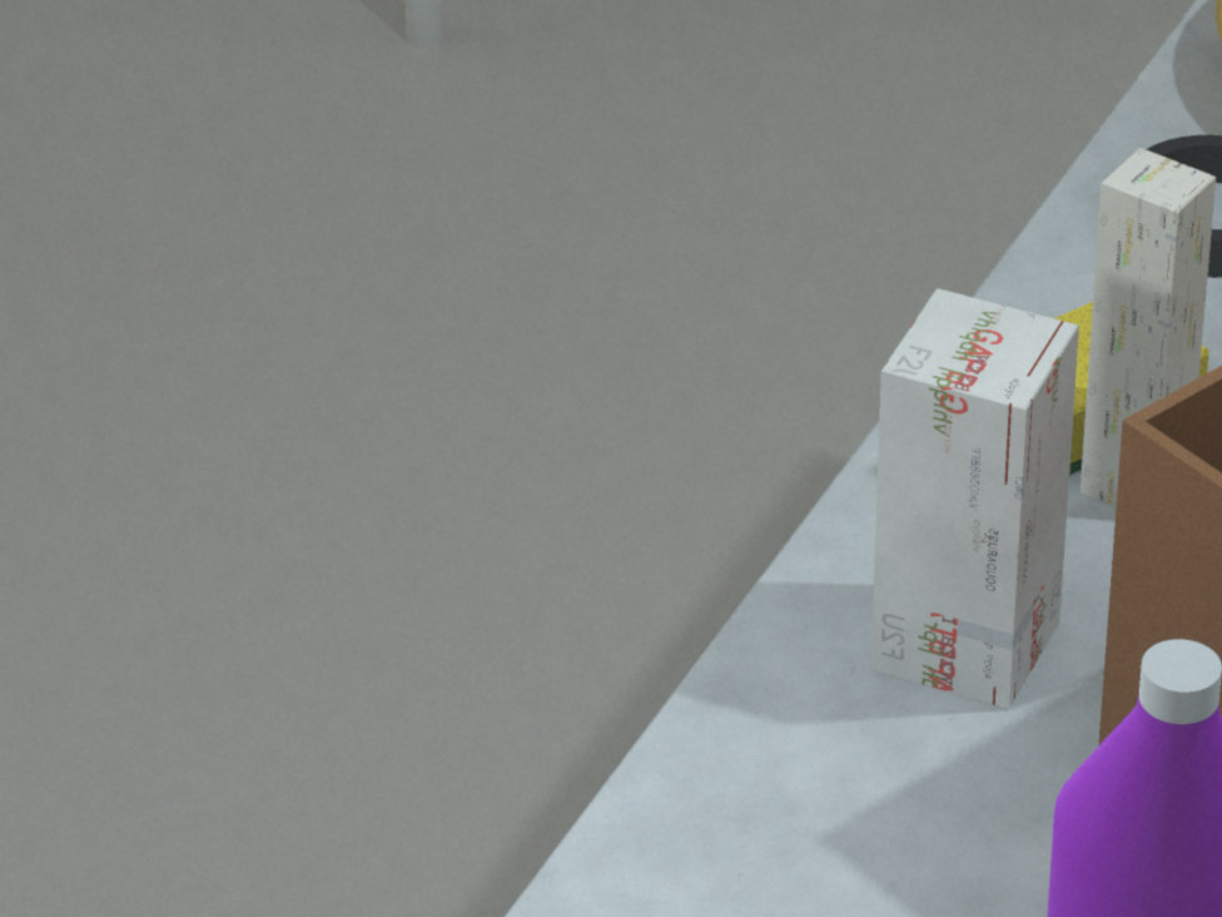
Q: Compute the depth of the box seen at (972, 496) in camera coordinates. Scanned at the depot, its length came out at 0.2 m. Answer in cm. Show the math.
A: Actual span = 20.0 cm (your figure)
Endpoints: (957, 693), (983, 301)
Apparent span = √((983 − 957)² + (693 − 301)²) = 393 px
Focal length ≈ 4890 px
Distance from the camera = focal length × actual span ÷ apparent span = 4890 × 20.0 ÷ 393 = 248.9 cm
